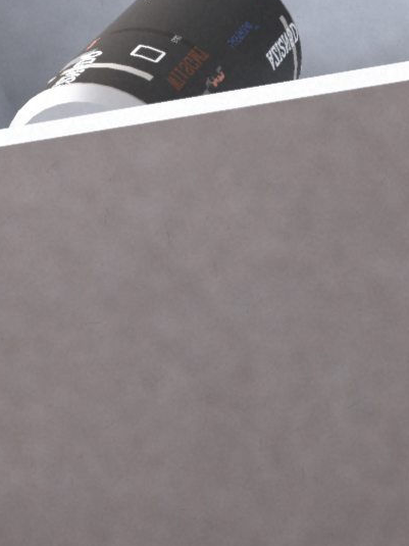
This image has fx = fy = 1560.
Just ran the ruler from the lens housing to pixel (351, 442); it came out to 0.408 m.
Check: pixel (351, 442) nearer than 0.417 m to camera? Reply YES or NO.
YES
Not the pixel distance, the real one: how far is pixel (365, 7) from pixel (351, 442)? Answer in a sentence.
It comes to 0.285 m.
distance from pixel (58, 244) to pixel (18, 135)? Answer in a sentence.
I get 0.031 m.
